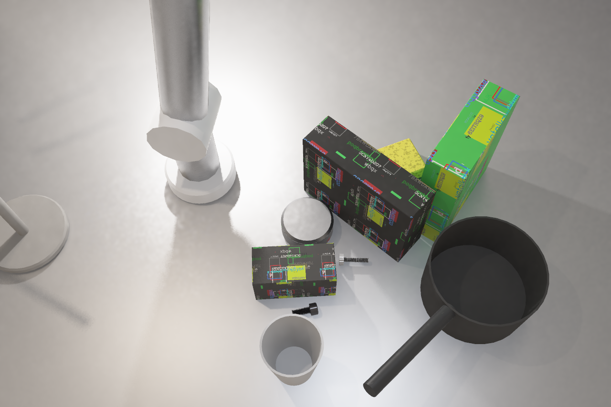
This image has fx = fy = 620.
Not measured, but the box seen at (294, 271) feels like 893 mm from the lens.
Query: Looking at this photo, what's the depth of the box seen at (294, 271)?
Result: 912 mm
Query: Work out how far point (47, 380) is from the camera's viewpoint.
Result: 905 mm
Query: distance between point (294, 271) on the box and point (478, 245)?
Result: 308 mm
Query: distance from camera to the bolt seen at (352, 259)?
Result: 979 mm
